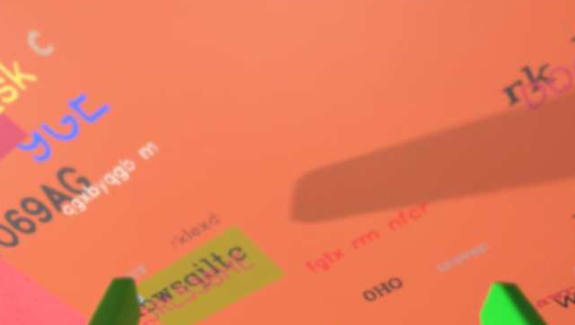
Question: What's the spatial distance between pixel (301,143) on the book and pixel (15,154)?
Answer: 5.9 centimetres

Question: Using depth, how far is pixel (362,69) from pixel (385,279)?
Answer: 5.5 centimetres

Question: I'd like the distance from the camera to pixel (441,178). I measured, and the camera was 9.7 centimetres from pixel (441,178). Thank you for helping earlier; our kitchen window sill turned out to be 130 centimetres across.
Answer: 9.7 centimetres

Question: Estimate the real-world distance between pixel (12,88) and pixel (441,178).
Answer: 8.8 centimetres

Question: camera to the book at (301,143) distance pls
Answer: 9.2 centimetres

